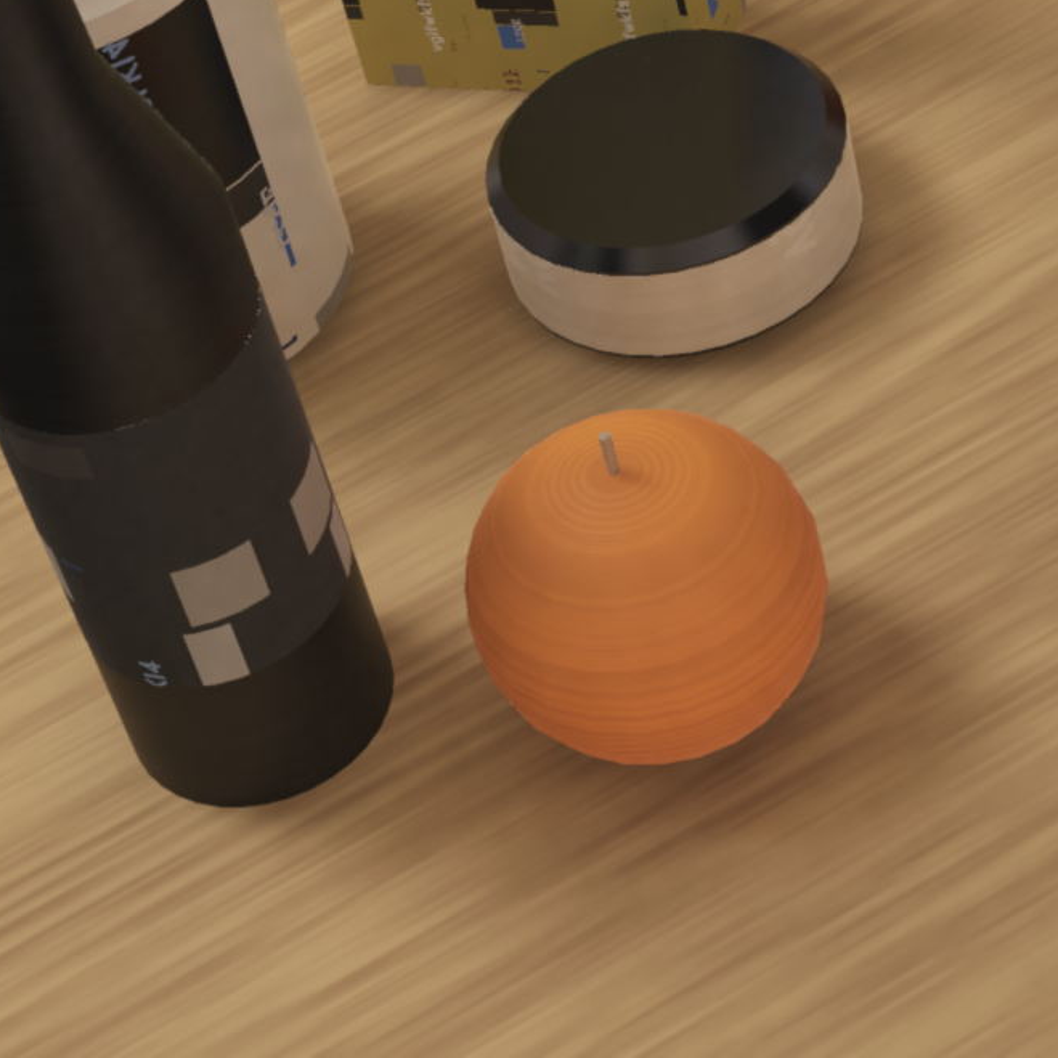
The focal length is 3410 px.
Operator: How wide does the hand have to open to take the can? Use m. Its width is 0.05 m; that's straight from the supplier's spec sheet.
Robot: 0.05 m
